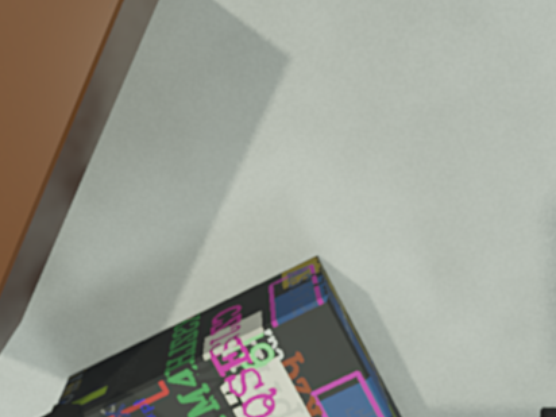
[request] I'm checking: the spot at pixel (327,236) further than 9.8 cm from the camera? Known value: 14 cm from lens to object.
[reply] Yes
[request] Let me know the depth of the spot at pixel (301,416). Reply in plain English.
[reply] It's 12.6 cm away.
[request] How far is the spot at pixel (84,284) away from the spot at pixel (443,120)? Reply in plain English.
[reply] 6.4 cm
